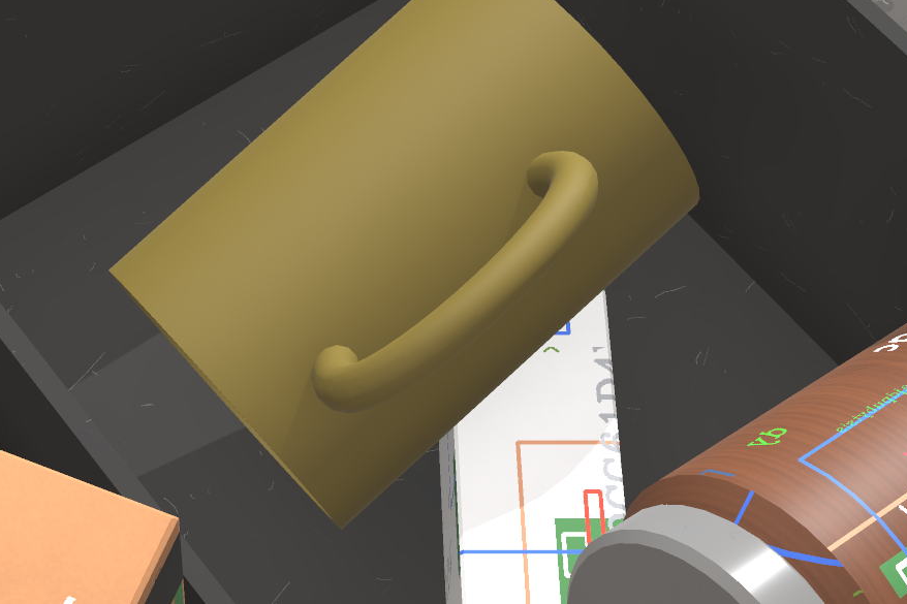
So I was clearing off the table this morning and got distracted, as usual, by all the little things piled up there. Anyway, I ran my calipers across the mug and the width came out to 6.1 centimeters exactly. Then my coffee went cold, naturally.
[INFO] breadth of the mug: 6.1 centimeters.
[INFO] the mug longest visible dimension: 8.8 centimeters.
